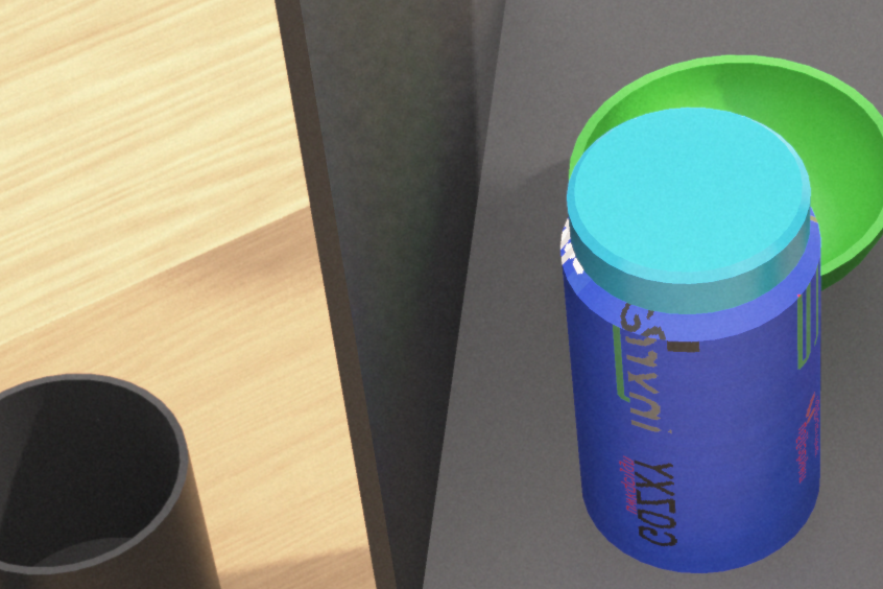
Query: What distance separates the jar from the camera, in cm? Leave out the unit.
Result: 76.3
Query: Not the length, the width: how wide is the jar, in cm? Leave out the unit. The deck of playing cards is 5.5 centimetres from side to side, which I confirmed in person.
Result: 6.3
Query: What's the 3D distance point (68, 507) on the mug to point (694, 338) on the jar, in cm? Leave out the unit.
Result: 49.4
